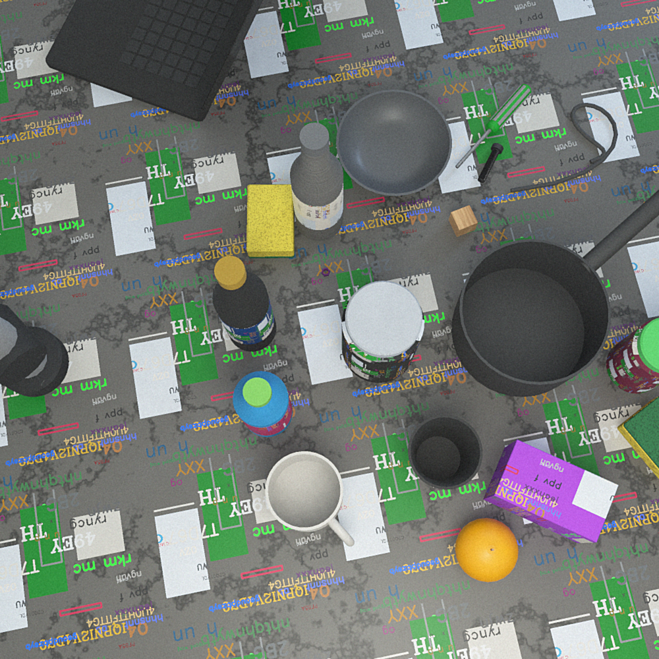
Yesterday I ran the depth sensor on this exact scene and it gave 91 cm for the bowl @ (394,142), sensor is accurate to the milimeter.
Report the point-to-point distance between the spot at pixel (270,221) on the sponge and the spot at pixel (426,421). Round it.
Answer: 25 cm
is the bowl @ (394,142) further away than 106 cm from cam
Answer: No
